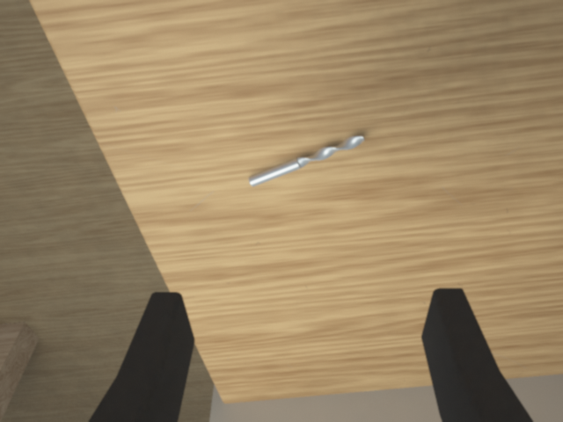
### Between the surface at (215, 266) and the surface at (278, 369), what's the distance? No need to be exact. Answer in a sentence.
Going straight from the surface at (215, 266) to the surface at (278, 369) covers 0.13 m.

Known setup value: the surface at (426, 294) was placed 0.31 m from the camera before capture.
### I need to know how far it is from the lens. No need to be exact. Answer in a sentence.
Relative to the camera, the surface at (426, 294) sits at a depth of 0.31 m.

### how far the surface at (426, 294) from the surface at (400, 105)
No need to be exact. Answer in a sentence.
The direct distance between the surface at (426, 294) and the surface at (400, 105) works out to 0.15 m.

